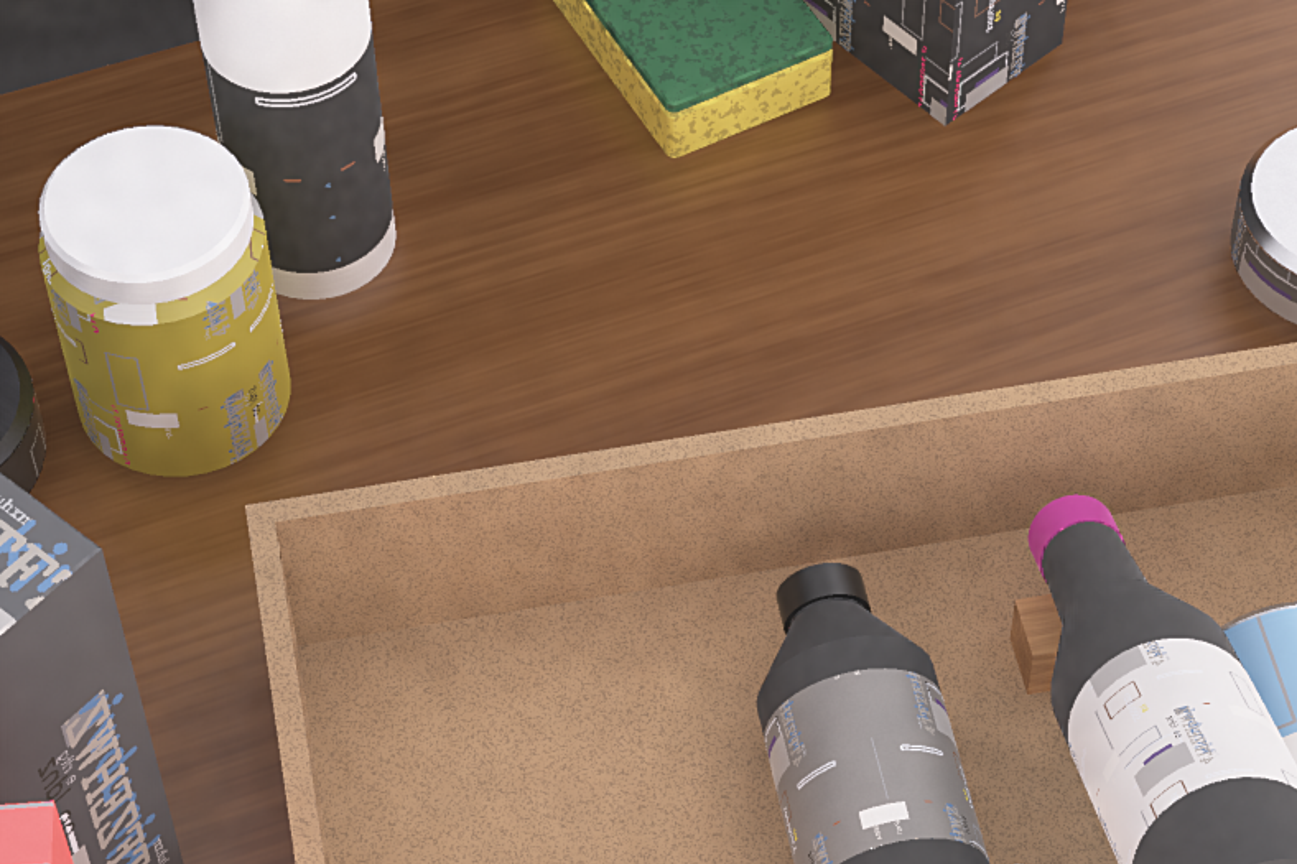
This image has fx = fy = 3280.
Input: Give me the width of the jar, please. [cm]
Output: That'd be about 7.4 centimetres.
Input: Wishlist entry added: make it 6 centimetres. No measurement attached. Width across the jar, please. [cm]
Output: Approximately 7.4 centimetres.
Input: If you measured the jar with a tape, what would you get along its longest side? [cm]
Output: It measures roughly 12.5 centimetres.
